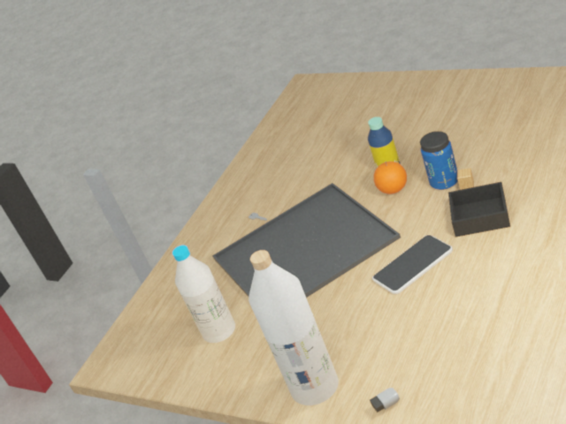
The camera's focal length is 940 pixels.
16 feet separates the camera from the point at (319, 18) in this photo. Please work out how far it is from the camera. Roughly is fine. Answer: 16 feet
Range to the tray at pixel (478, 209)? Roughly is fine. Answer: About 6 feet
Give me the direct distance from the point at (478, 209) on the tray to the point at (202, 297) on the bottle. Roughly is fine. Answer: About 2 feet
